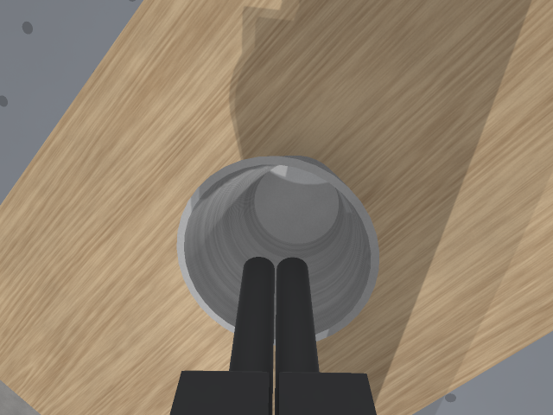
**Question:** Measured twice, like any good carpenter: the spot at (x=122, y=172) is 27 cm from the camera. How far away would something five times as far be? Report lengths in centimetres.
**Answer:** 135 centimeters

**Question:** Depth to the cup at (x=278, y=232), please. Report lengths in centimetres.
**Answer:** 25.8 centimeters

